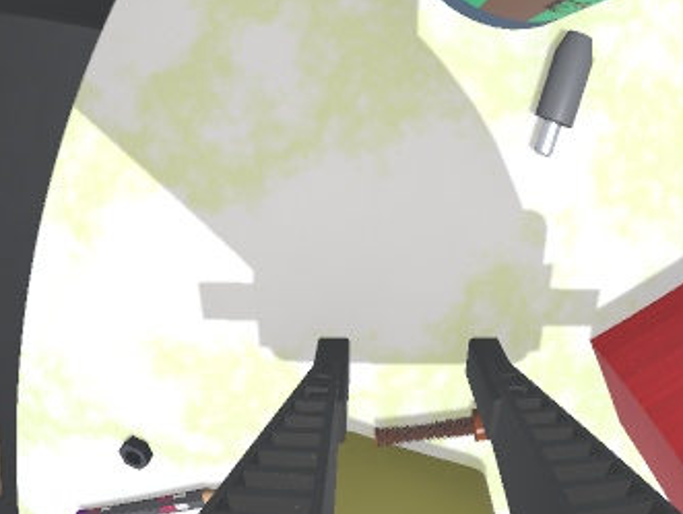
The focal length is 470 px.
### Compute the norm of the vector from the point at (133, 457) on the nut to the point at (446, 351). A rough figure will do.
I get 14 centimetres.

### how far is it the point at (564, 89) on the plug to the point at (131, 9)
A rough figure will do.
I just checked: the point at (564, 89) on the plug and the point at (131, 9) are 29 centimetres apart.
I get 29 centimetres.

